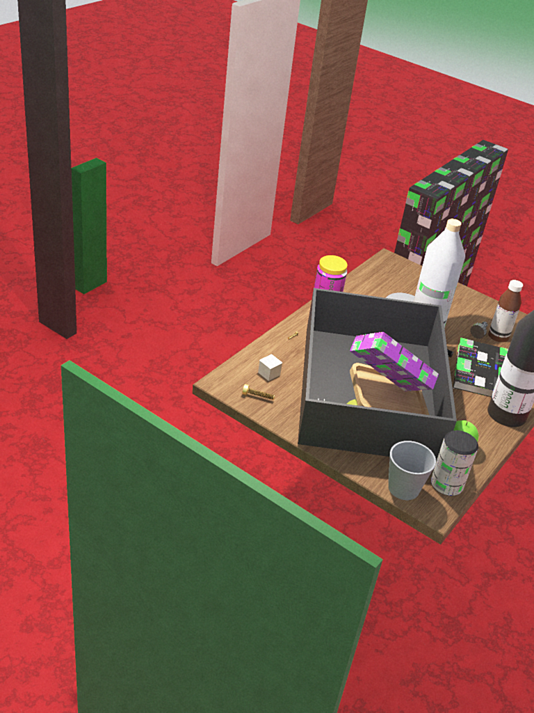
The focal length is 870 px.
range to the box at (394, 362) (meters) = 1.8
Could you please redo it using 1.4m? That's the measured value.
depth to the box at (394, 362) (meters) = 1.4
